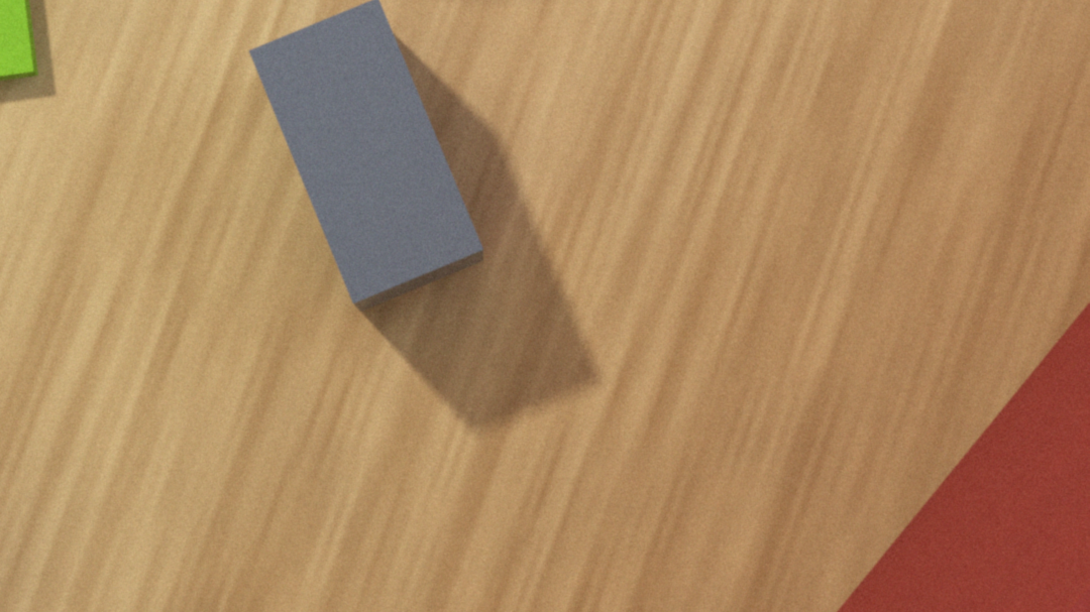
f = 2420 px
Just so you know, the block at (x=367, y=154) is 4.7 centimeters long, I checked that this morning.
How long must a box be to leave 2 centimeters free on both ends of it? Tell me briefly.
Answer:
That comes to 8.7 centimeters.
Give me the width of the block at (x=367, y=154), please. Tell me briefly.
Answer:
2.3 centimeters
